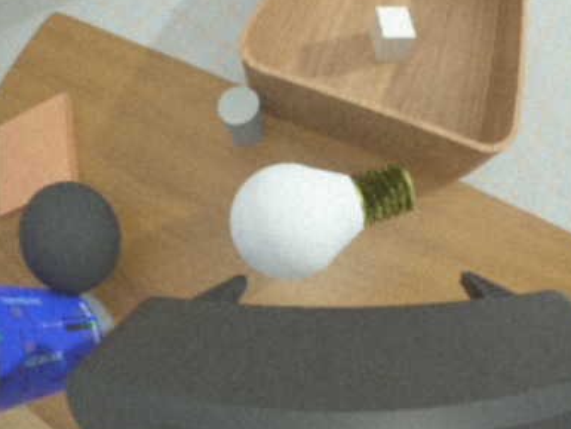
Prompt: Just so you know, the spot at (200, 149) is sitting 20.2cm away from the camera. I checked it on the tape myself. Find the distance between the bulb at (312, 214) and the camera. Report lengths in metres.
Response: The bulb at (312, 214) sits 0.141 m from the camera.

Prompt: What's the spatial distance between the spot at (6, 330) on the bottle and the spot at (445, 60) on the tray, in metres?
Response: The segment joining the spot at (6, 330) on the bottle and the spot at (445, 60) on the tray has a length of 0.27 m.

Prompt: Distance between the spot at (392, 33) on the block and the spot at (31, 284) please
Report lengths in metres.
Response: In the real scene, the spot at (392, 33) on the block and the spot at (31, 284) are separated by 0.268 m, point to point.

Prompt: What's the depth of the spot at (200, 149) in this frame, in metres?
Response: The distance from the camera to the spot at (200, 149) is 0.202 m.

